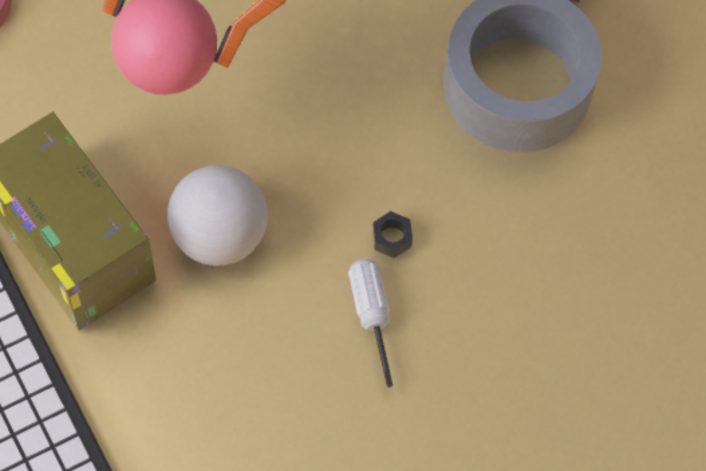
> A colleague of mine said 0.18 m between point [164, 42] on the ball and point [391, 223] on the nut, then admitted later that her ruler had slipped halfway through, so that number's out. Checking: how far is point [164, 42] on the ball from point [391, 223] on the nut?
Straight line: 0.22 m.
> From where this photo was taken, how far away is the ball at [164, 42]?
Around 1.15 m.
